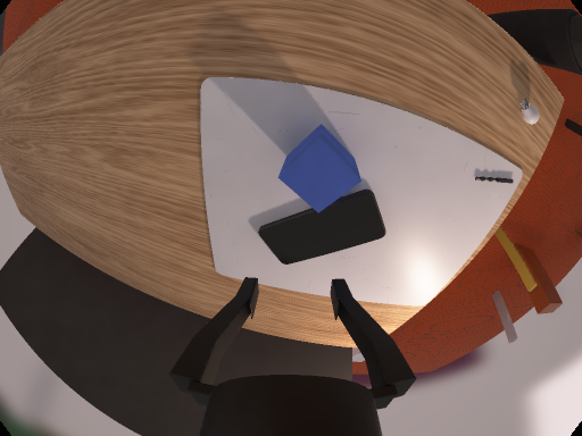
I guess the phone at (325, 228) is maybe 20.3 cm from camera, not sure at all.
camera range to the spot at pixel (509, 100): 12.7 cm
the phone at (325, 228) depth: 25.5 cm
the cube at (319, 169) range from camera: 16.8 cm
